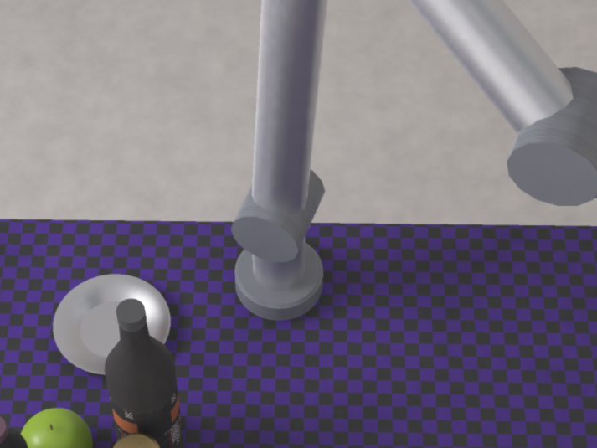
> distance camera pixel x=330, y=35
3.31 m
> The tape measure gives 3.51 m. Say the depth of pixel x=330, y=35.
3.51 m
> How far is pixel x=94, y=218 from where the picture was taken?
3.21 m
